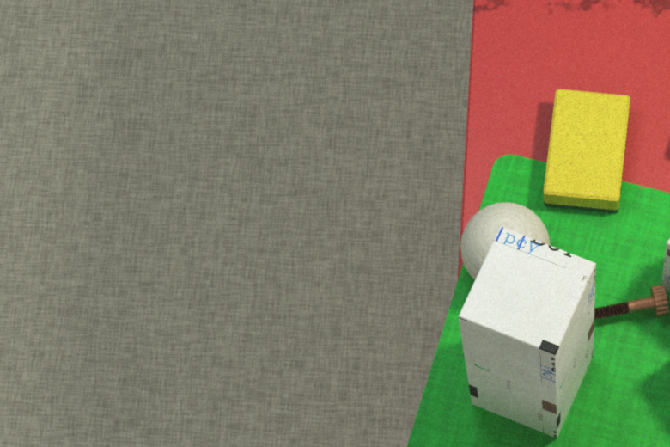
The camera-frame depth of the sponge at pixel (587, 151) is 1.5 meters.
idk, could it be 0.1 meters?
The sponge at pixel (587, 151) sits 1.5 meters from the camera.
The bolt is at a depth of 1.5 meters.
